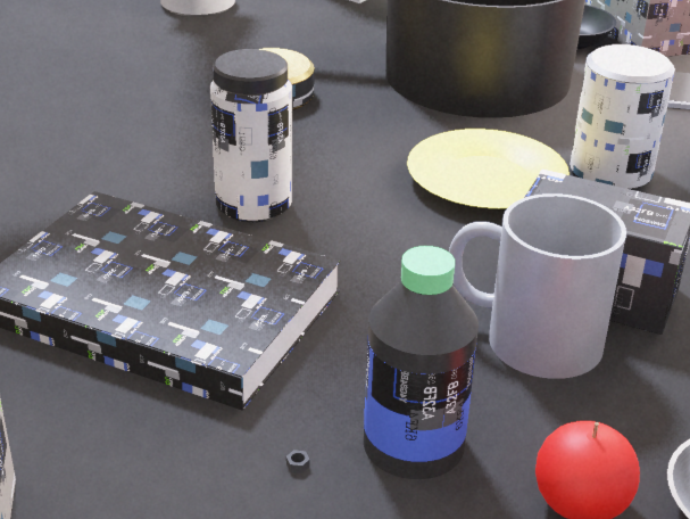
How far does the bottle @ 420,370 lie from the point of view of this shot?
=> approximately 63.8 centimetres
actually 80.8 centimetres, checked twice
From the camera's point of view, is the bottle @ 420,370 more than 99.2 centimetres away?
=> no
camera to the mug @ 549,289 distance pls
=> approximately 92.4 centimetres
